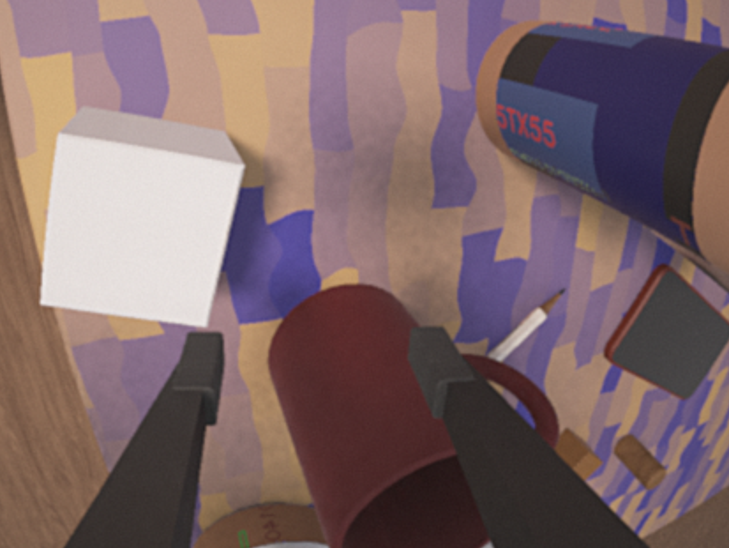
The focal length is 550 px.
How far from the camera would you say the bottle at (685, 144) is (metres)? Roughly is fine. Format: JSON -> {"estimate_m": 0.12}
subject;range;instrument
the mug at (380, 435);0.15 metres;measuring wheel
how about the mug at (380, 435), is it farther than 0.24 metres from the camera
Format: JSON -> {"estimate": false}
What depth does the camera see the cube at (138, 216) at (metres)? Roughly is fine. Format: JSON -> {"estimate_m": 0.13}
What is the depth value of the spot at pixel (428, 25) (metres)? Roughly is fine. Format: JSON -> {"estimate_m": 0.19}
